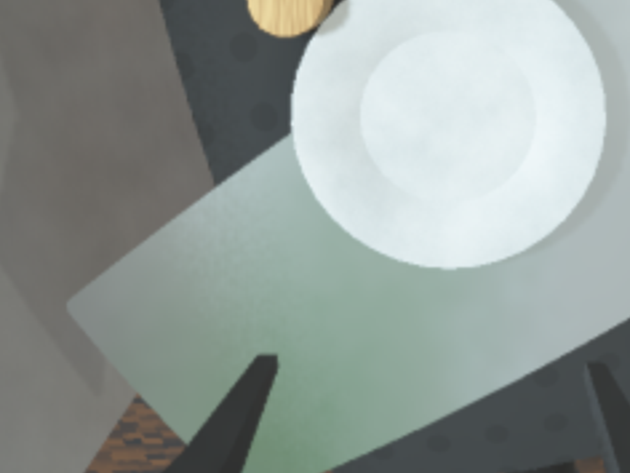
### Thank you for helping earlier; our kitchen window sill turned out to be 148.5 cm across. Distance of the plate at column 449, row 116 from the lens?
Approx. 39.6 cm

